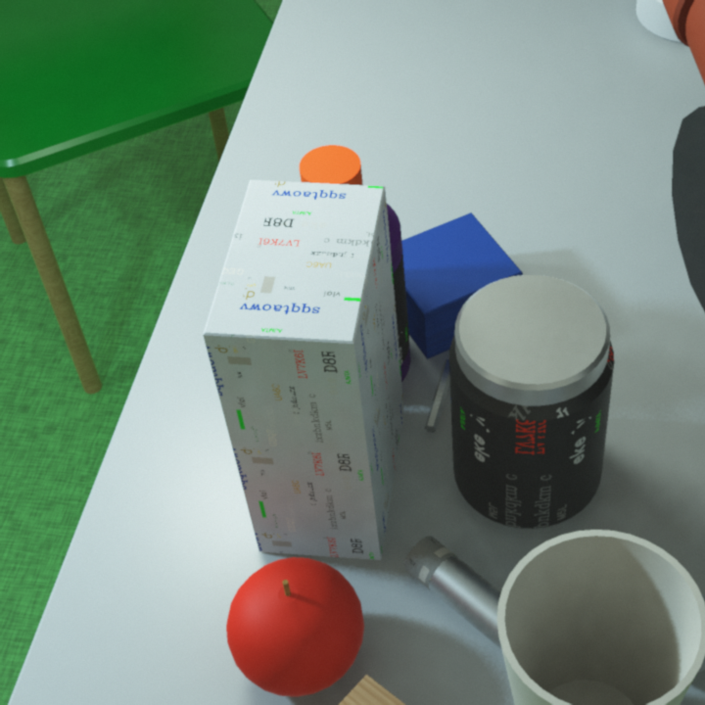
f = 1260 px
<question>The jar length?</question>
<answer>about 129 millimetres</answer>
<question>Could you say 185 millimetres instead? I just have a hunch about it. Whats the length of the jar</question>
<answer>about 129 millimetres</answer>
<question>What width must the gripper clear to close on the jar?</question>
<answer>about 75 millimetres</answer>
